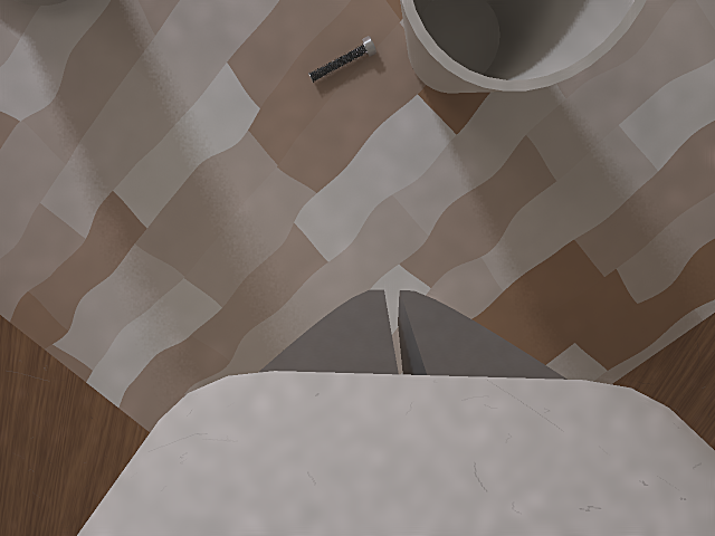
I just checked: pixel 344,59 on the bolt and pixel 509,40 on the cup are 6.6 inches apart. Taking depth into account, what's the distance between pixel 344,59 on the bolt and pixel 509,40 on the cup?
6.6 inches.
